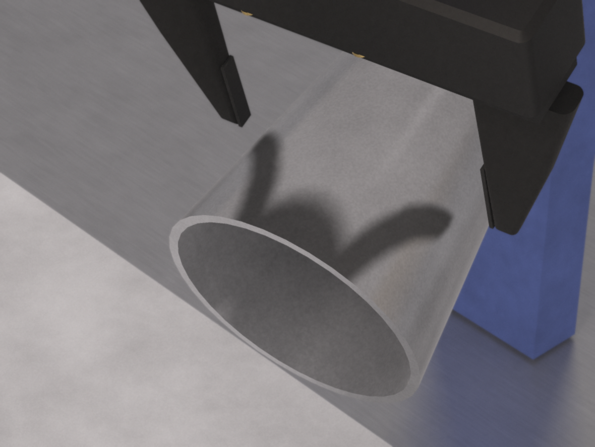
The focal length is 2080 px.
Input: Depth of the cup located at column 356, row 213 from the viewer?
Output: 565 millimeters
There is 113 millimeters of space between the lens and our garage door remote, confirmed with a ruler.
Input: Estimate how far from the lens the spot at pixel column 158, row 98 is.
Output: 2655 millimeters
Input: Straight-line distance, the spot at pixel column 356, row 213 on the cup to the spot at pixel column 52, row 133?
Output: 2045 millimeters
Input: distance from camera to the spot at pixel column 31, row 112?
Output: 2623 millimeters
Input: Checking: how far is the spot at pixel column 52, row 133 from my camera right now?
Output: 2582 millimeters
